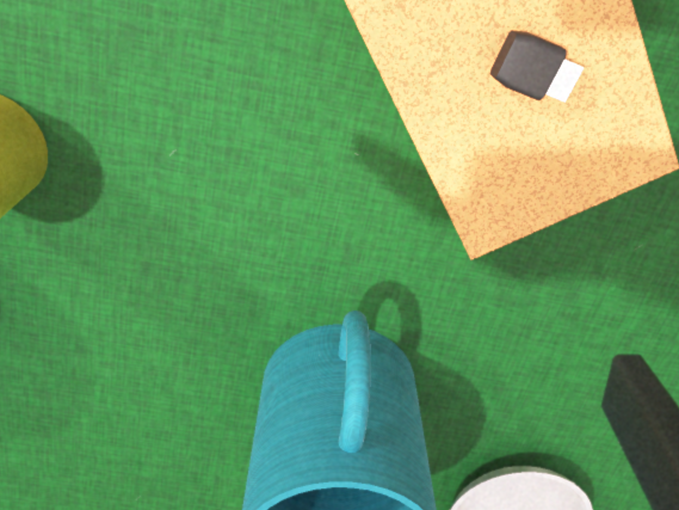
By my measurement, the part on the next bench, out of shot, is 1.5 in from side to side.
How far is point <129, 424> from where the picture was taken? About 14.3 in
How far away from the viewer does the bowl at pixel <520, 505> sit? About 15.4 in
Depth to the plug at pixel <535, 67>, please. About 9 in
